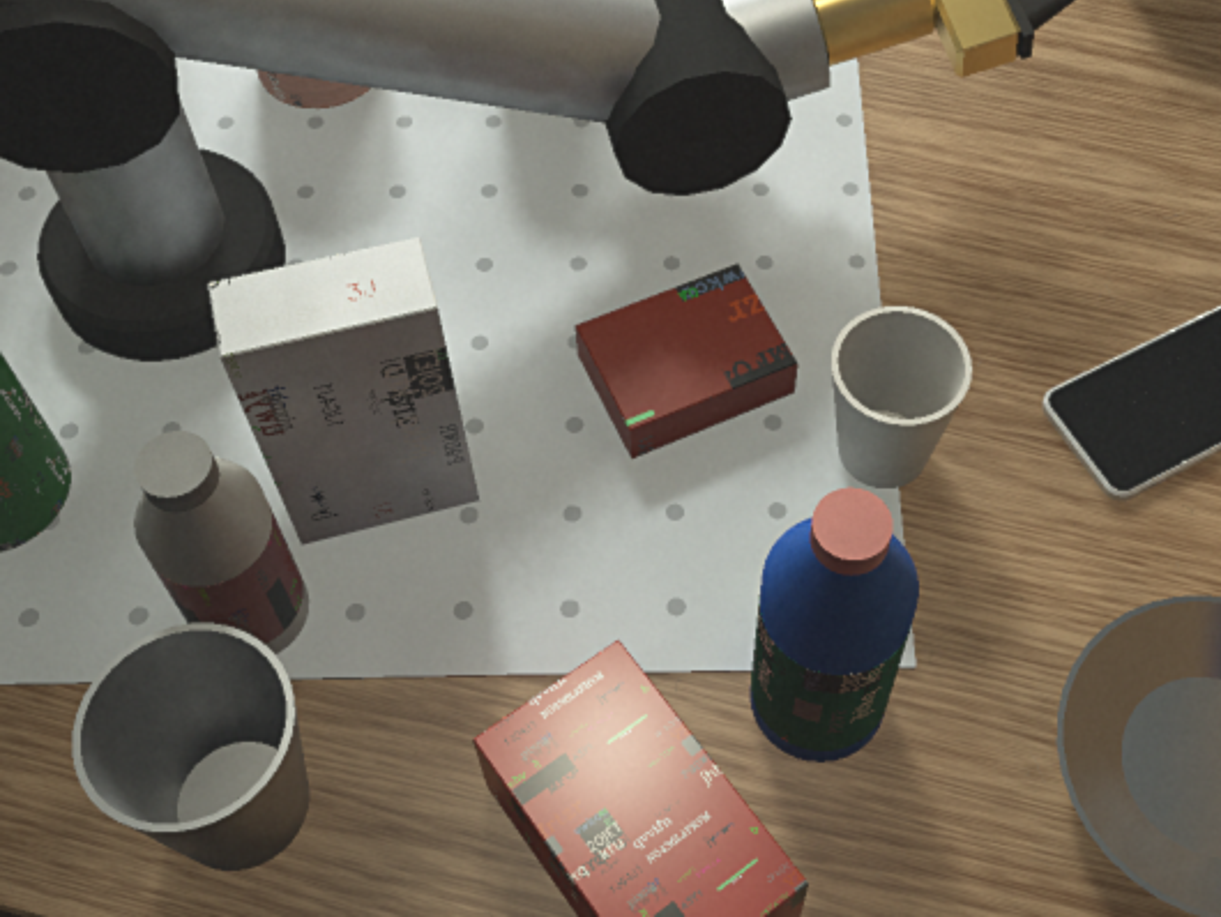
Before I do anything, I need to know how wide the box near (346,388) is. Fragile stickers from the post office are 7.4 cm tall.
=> 8.6 cm
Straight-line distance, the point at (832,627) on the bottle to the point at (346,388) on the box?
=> 22.8 cm
